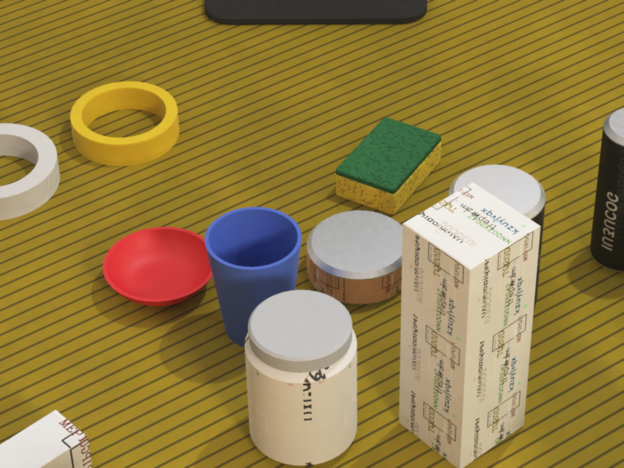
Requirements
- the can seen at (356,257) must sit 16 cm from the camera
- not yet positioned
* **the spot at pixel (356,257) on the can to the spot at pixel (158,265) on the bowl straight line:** 17 cm.
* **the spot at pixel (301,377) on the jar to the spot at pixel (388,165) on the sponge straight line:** 33 cm.
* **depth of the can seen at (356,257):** 140 cm.
